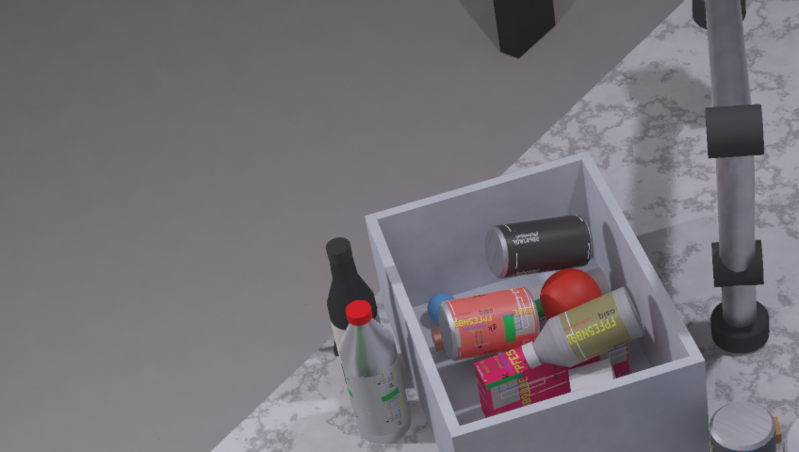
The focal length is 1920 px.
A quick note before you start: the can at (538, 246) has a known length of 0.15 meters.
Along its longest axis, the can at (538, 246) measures 0.15 meters.
